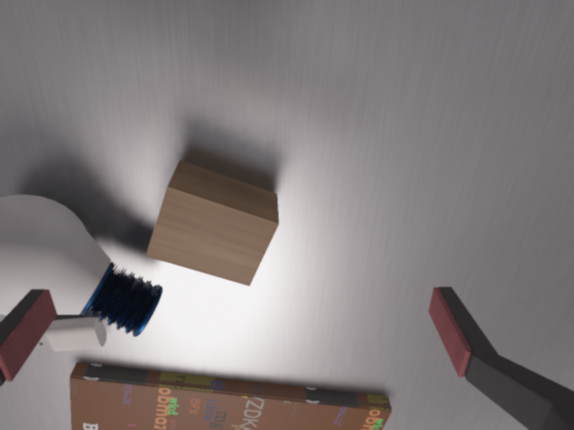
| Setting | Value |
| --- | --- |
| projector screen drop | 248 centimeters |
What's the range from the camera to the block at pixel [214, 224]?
About 17 centimeters

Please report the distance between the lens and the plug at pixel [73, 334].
About 21 centimeters

